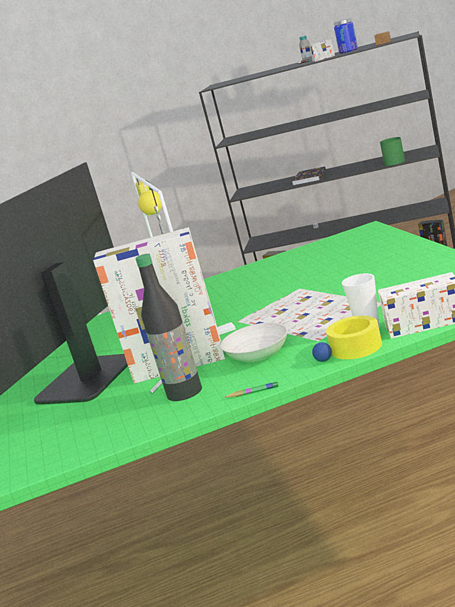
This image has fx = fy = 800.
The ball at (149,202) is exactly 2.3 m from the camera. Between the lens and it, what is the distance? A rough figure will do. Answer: 2.3 m
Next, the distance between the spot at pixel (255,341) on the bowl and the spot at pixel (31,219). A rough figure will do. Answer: 0.6 m
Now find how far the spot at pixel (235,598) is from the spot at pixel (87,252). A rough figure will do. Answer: 1.1 m
